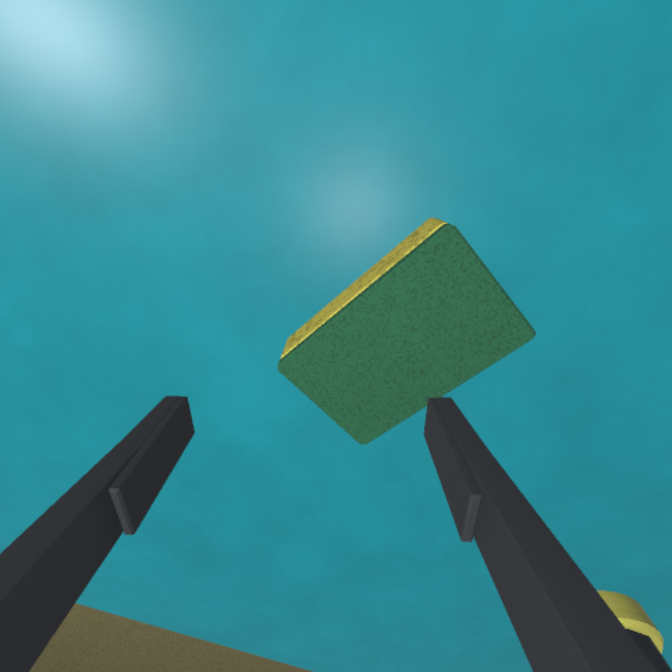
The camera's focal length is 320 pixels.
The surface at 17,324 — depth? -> 18 centimetres
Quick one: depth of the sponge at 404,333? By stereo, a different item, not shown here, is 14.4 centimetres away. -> 14.2 centimetres
